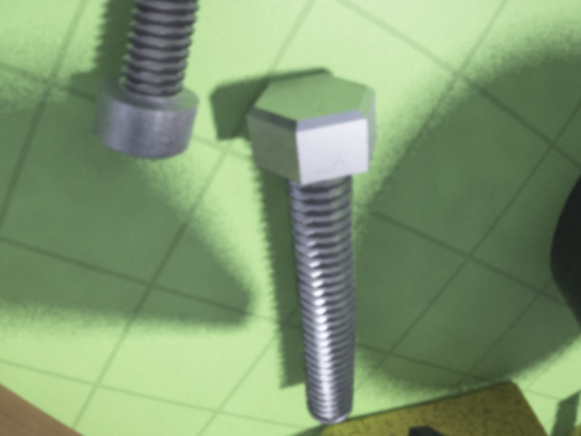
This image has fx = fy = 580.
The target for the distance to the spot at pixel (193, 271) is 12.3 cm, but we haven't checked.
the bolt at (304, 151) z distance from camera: 8.4 cm
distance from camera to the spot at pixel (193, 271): 11.4 cm
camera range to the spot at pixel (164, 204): 10.4 cm
